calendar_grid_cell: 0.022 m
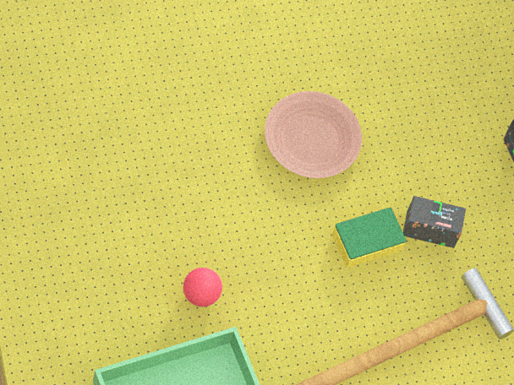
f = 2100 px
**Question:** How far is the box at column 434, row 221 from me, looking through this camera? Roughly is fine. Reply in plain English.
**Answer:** I'd say 3.1 m.

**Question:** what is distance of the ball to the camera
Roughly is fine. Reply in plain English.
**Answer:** Maybe 3 m.

